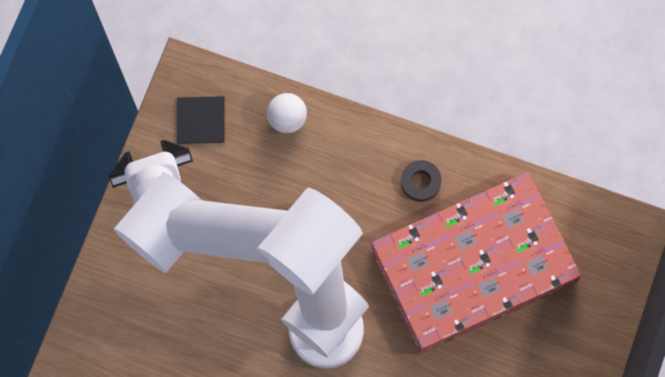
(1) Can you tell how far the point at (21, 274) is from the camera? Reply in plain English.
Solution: In camera coordinates, the point at (21, 274) has a depth of 2.91 m.
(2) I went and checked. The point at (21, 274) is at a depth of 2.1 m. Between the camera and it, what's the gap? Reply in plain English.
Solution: The range from the camera to the point at (21, 274) is 2.1 m.
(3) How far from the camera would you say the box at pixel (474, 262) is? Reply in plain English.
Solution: The distance between the lens and the box at pixel (474, 262) is 1.87 m.
